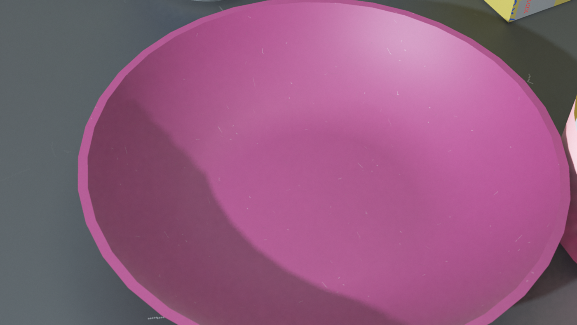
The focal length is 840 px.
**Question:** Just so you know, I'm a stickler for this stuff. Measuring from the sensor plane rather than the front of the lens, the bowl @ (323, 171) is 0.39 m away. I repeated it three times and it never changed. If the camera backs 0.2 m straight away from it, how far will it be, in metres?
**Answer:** 0.59 m.

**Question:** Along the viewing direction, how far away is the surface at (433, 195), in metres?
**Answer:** 0.38 m.

